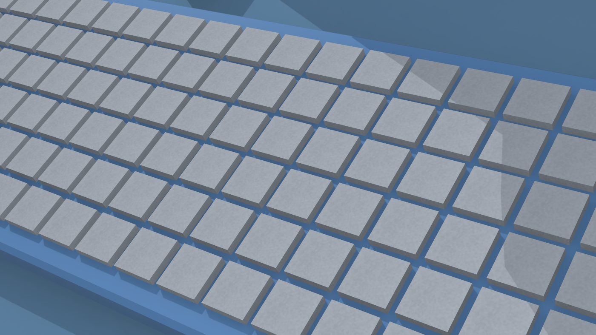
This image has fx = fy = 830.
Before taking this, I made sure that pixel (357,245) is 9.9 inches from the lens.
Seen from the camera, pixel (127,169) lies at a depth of 11.8 inches.
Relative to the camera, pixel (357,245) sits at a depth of 9.9 inches.
